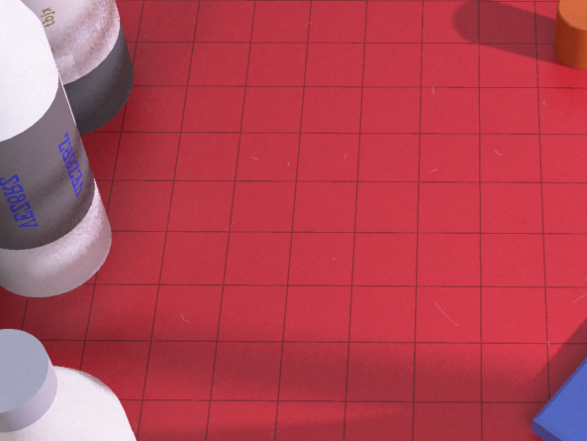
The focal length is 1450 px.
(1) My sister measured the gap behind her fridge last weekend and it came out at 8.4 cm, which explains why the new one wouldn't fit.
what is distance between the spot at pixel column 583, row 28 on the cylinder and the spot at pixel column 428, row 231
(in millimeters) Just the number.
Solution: 131
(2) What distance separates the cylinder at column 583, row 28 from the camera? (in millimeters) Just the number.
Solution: 713
